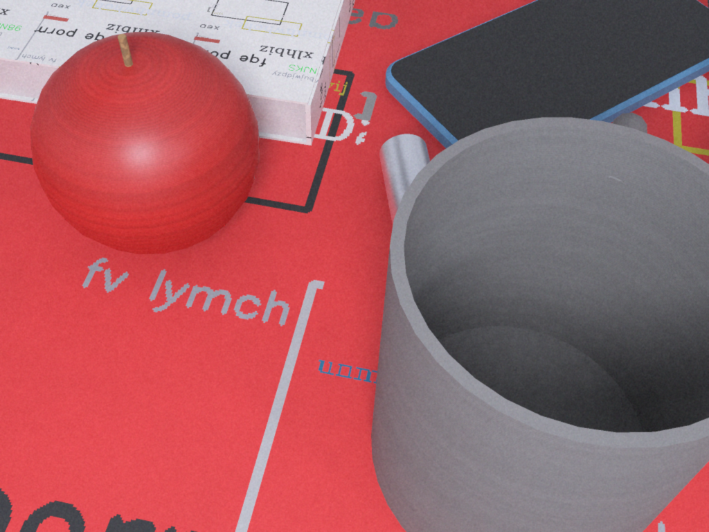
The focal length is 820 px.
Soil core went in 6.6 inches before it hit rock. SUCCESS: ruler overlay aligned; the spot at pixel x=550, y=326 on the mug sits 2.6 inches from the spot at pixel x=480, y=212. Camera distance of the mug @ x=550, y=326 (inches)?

10.6

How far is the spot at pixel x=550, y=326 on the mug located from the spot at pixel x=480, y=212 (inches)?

2.6

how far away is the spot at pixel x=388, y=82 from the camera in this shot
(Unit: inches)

13.5

